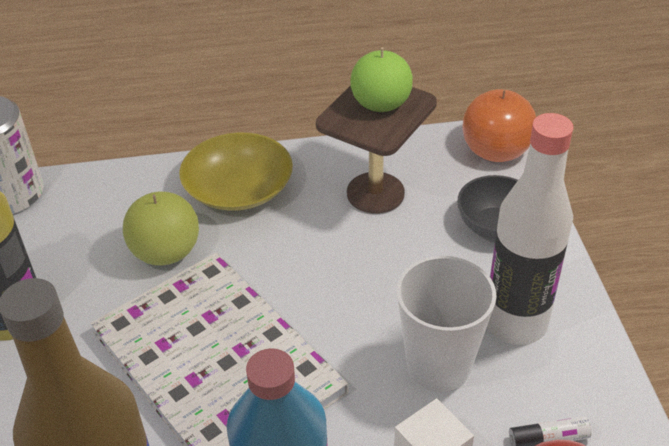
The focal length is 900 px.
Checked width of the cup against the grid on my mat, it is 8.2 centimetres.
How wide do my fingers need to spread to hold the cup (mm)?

82

